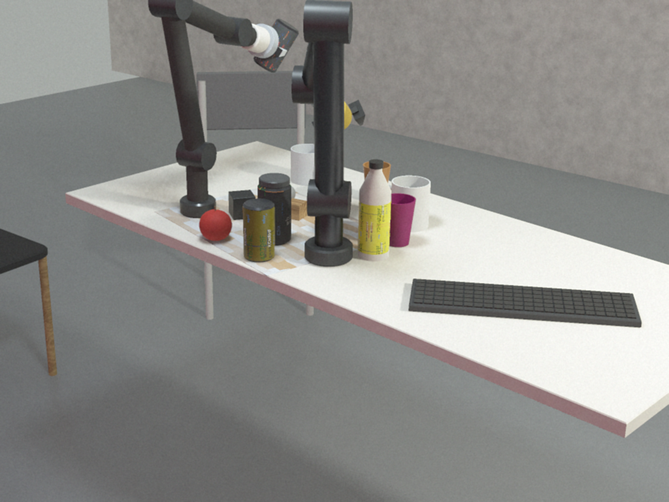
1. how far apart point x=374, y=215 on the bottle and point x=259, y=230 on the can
24 centimetres.
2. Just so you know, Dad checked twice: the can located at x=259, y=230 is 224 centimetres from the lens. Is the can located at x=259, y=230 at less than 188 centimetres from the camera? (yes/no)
No.
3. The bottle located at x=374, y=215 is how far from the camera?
225 centimetres.
